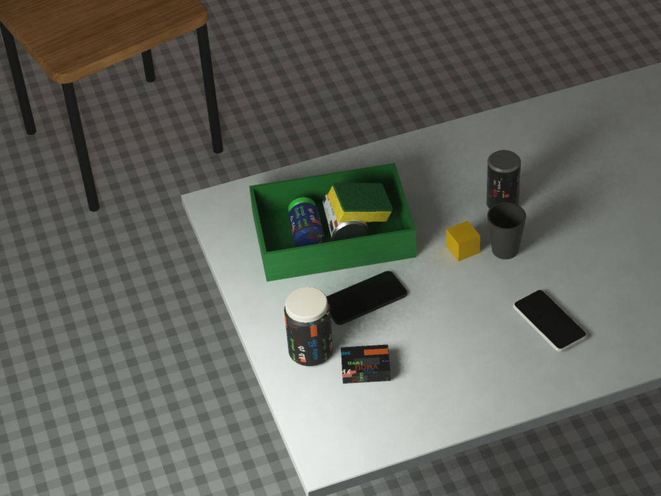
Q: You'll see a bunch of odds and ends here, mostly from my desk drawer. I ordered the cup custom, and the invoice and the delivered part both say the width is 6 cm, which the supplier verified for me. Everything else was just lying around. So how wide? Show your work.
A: Actual size ≈ 6.0 cm (given)
Answer: 6.0 cm
